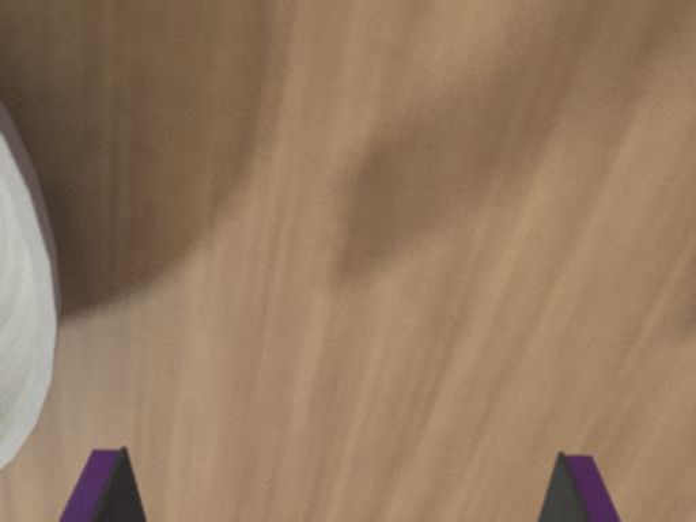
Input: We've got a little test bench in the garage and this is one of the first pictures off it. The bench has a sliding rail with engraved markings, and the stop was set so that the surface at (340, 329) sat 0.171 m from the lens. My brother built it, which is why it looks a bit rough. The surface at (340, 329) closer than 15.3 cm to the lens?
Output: no
